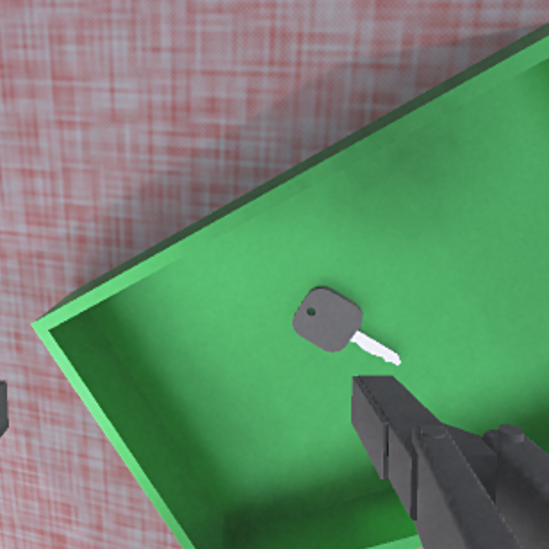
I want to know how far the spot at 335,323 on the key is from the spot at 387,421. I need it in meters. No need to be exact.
about 0.12 m
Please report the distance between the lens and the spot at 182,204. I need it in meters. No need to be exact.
about 0.25 m
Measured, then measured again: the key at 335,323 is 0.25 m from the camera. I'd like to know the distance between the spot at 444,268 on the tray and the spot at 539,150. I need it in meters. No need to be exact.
about 0.06 m
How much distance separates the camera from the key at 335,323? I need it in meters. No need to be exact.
0.25 m
